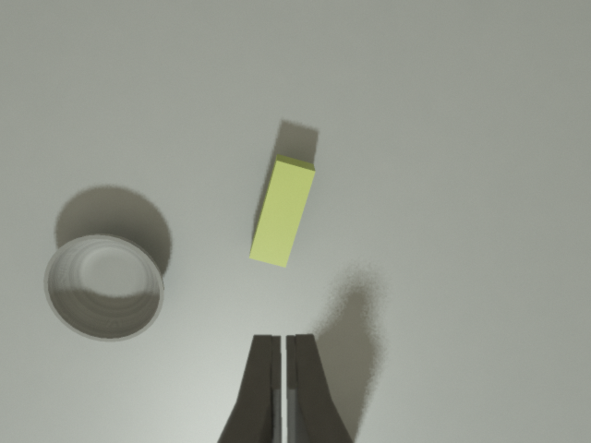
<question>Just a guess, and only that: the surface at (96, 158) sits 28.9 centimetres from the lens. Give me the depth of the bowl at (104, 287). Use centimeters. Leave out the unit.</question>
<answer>41.1</answer>
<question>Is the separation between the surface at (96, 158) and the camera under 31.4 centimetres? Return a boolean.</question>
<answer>false</answer>
